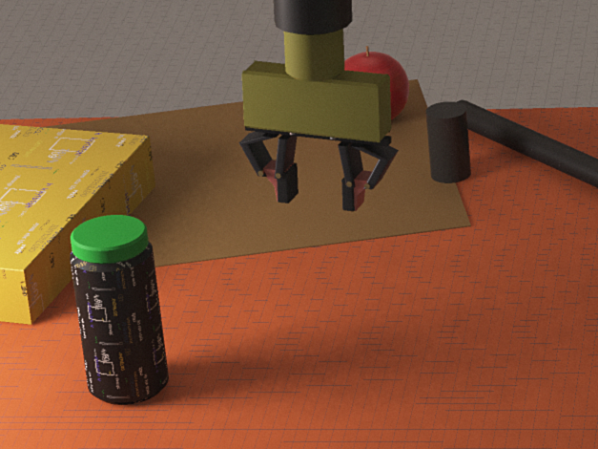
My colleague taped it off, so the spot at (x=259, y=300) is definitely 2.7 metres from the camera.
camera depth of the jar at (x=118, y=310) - 2.5 metres
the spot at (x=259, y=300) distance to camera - 2.7 metres
